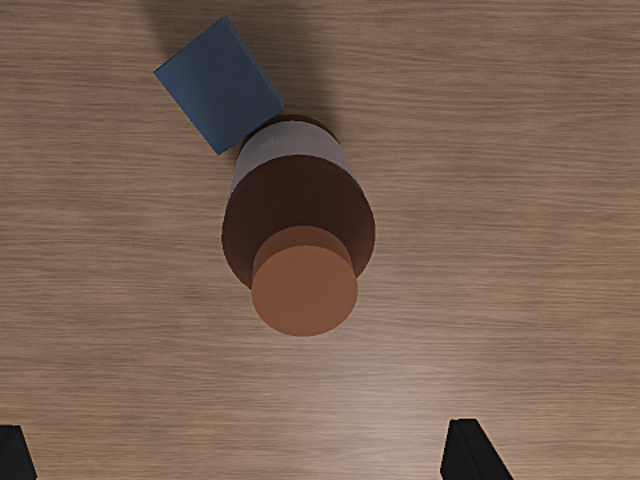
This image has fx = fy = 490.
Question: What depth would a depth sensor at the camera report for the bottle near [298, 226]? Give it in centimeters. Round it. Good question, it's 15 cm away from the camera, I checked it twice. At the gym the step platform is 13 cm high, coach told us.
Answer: 15

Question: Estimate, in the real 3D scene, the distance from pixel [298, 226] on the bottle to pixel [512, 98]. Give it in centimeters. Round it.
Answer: 15

